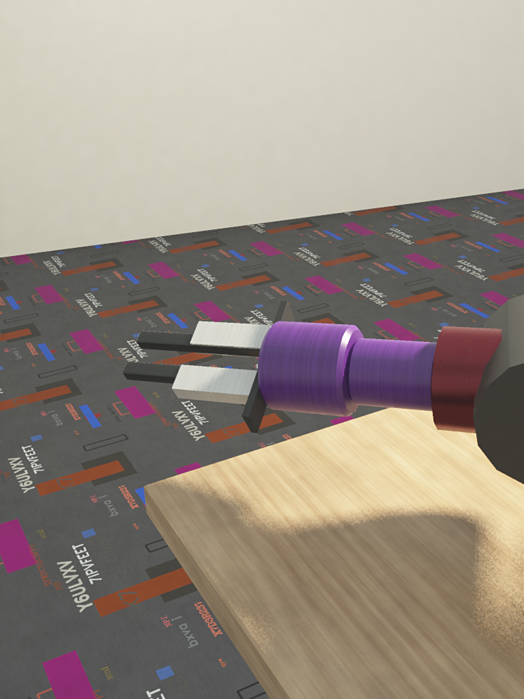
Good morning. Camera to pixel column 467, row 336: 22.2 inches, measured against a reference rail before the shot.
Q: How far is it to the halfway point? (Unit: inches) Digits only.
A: 11.1
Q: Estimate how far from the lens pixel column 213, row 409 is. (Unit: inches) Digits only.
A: 82.1
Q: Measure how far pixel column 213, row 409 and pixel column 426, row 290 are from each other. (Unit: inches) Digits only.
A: 37.3
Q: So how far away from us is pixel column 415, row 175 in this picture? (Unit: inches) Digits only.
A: 136.1
